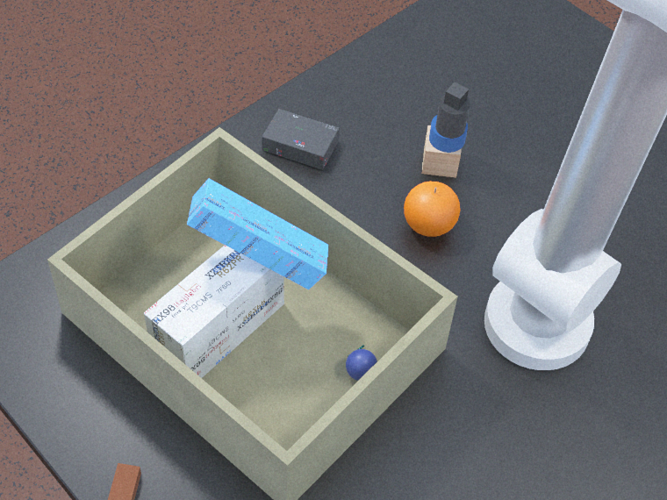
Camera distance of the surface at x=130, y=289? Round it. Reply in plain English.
1.5 meters.

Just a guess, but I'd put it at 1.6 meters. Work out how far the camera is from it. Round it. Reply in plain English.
Estimated at 1.5 meters.

